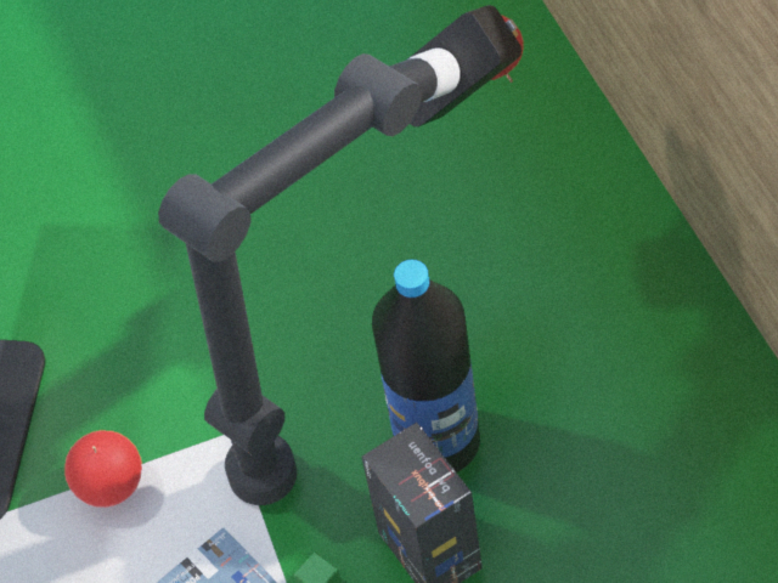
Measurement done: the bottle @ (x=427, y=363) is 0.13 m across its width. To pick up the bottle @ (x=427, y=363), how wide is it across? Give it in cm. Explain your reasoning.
True size = 13.0 cm (from the question)
Answer: 13.0 cm
